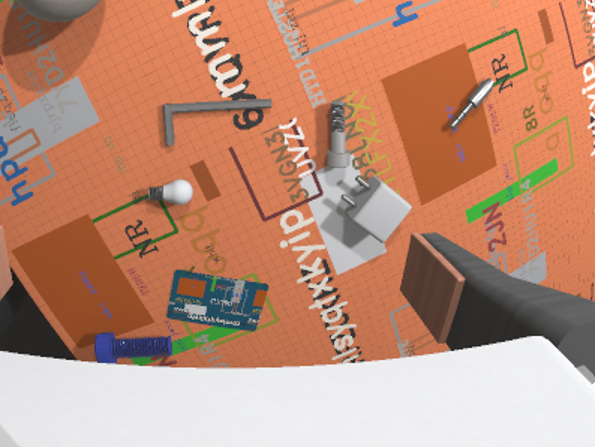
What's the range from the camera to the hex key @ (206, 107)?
Around 12.3 inches.
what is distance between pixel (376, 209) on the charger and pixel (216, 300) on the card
6.5 inches
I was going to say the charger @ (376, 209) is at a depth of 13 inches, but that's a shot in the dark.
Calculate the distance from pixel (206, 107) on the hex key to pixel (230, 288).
Around 6.4 inches.
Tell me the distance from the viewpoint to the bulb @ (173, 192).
Looks like 12.6 inches.
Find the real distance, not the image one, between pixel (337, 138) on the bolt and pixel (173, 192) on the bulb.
5.3 inches or so.
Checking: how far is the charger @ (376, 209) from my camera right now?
I'd say 13.9 inches.
